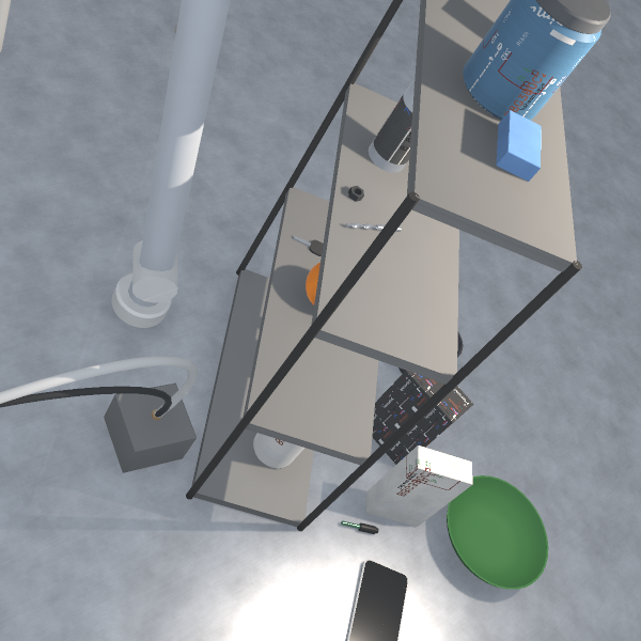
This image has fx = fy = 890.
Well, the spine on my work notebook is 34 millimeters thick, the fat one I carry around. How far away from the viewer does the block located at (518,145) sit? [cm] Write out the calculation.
Physical size ≈ 4.1 cm
Endpoints: (497, 144), (539, 147)
Apparent size = √((539 − 497)² + (147 − 144)²) = 42 px
Distance from the camera = focal length × physical size ÷ apparent size = 890 × 4.1 ÷ 42 = 86.9 cm
